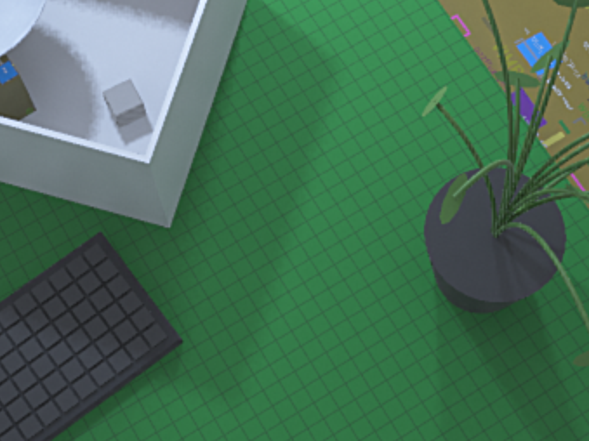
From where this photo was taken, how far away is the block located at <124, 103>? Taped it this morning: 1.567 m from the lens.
From what you told me, 1.567 m.
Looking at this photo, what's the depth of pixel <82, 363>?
1.491 m from the camera.
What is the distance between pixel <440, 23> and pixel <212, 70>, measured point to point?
0.305 m
